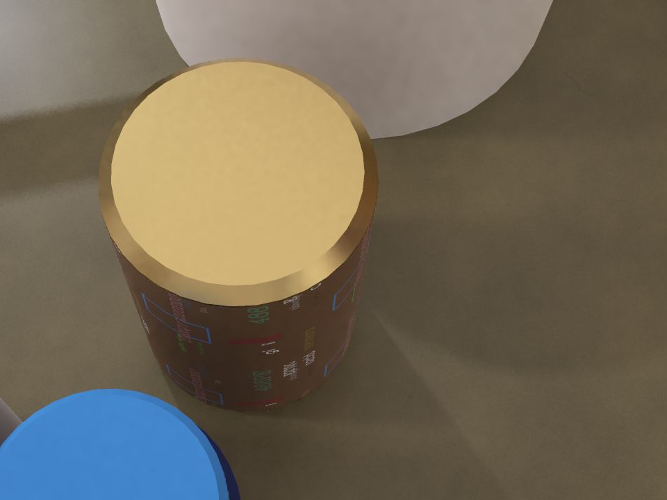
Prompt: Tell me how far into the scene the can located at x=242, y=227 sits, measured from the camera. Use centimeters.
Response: 26 cm.

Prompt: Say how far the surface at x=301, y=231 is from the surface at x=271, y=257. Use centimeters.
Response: 1 cm.

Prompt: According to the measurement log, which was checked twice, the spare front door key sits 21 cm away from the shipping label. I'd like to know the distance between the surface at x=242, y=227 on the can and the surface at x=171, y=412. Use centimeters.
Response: 5 cm.

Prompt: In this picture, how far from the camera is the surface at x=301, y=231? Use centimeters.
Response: 26 cm.

